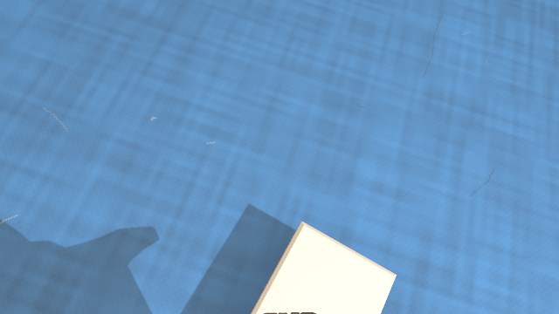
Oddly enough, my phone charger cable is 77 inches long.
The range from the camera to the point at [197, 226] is 6.6 inches.
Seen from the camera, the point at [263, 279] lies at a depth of 6.4 inches.
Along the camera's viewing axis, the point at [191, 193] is 6.9 inches out.
